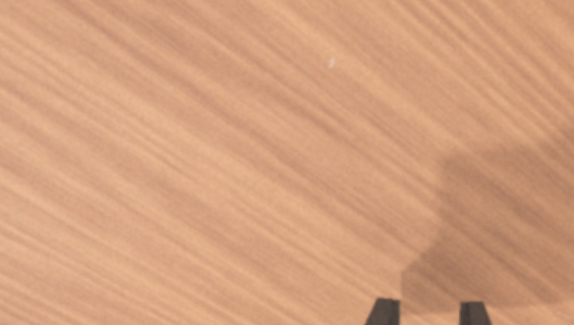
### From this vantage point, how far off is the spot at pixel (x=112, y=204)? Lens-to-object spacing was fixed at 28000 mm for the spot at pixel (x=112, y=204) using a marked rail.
It looks closer to 135 mm, so I'd double-check that 28000 mm.

